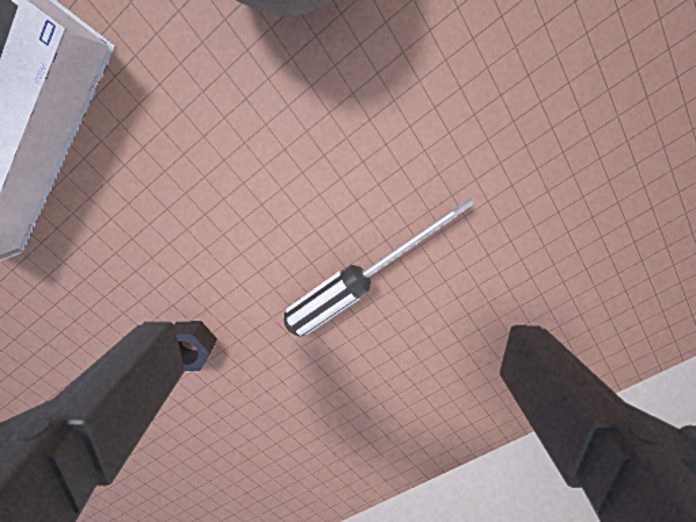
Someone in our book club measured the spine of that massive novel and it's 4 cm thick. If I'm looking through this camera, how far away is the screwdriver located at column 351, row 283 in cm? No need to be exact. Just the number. 17
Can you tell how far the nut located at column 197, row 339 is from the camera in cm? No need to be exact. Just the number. 18
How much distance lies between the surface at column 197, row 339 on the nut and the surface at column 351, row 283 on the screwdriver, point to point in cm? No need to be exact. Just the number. 9
